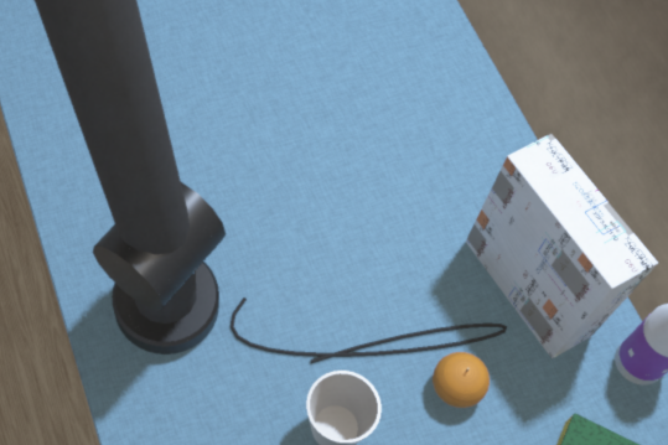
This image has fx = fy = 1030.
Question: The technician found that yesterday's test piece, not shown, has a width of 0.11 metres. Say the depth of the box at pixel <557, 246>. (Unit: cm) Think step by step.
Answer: Actual size ≈ 18.2 cm
Opposite edges: (496, 178), (609, 315)
Size in pixels = √((609 - 496)² + (315 - 178)²) = 178 px
Depth = focal length × actual size / size in pixels = 1030 × 18.2 / 178 = 105.3 cm
